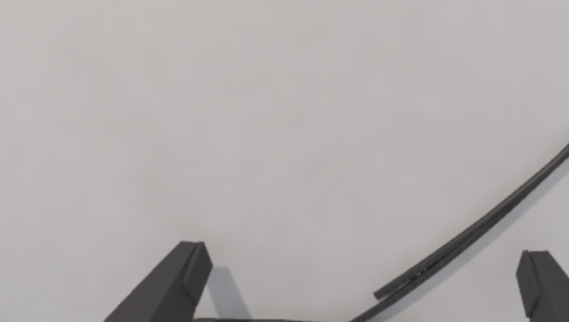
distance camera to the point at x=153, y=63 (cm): 13.4
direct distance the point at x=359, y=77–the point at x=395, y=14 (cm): 2.1
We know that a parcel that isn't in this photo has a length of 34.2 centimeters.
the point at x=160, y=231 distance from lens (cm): 15
